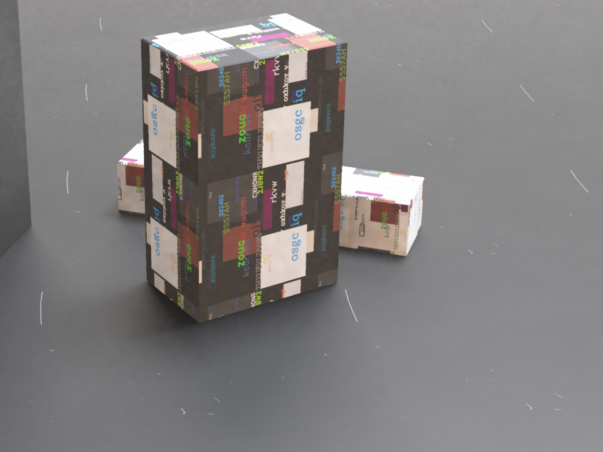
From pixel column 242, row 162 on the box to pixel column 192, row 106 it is 4.9 cm.
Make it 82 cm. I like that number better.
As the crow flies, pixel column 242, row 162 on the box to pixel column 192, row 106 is 4.9 cm.
